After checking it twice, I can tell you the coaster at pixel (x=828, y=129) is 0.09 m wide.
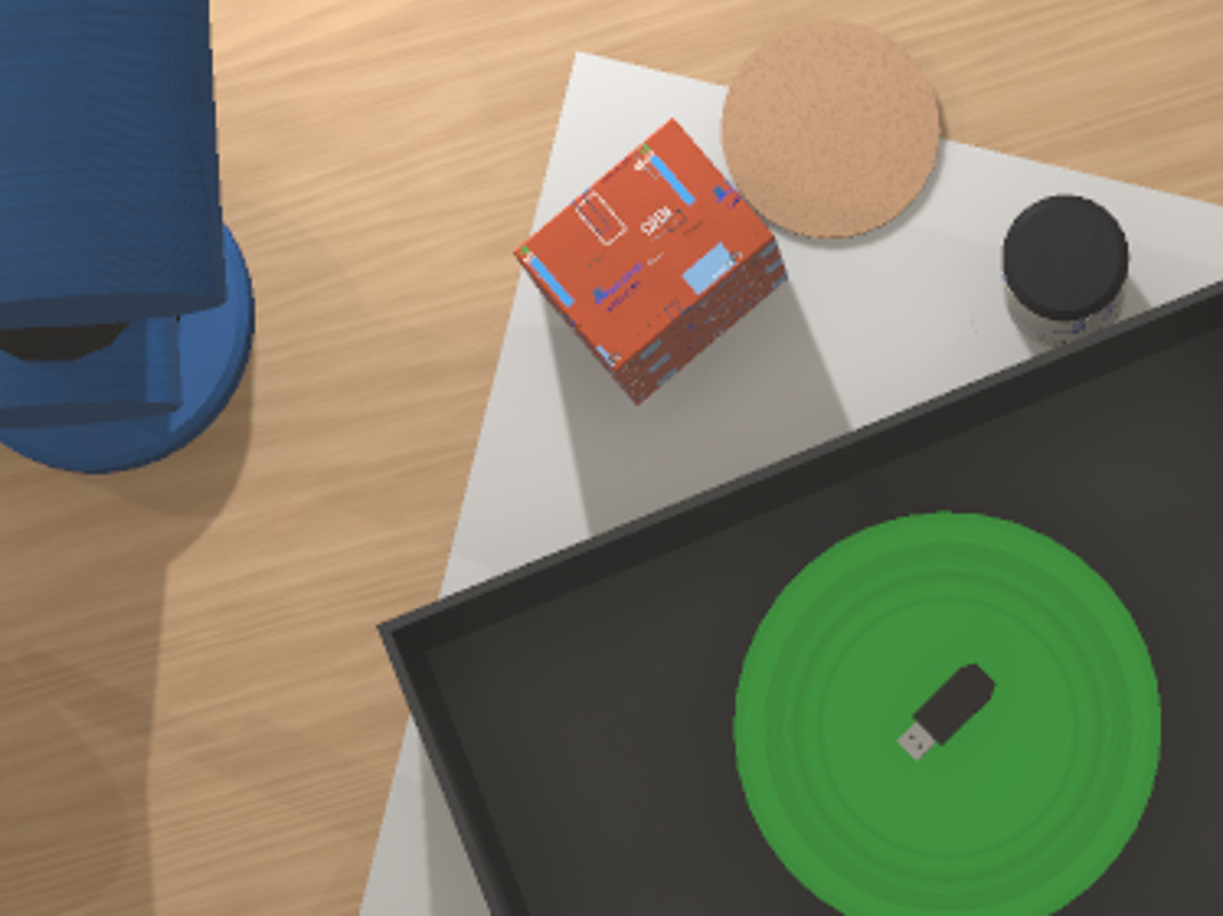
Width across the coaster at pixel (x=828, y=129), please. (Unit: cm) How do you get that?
Real size ≈ 9.0 cm (from the question)
There's nothing to calculate: the width is 9.0 cm.
